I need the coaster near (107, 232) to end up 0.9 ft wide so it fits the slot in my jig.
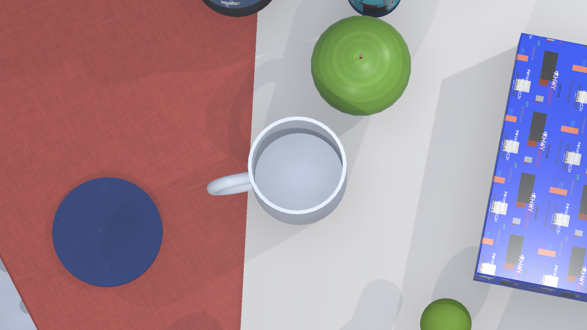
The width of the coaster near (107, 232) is 0.3 ft.
